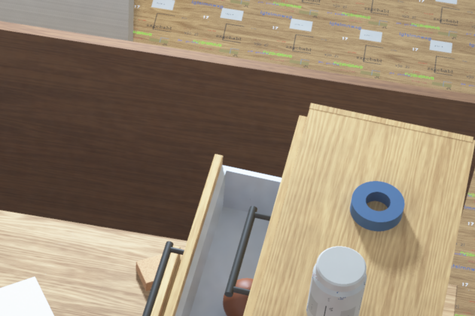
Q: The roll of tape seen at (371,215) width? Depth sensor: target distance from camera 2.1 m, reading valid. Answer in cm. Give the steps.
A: Distance = 210.0 cm (your figure)
Opposite edges: (351, 200), (403, 212)
Size in pixels = sqrt((403 - 351)^2 + (212 - 200)^2) = 53 px
Focal length: about 1640 px
True size = distance * size in pixels / focal length = 210.0 * 53 / 1640 = 6.8 cm
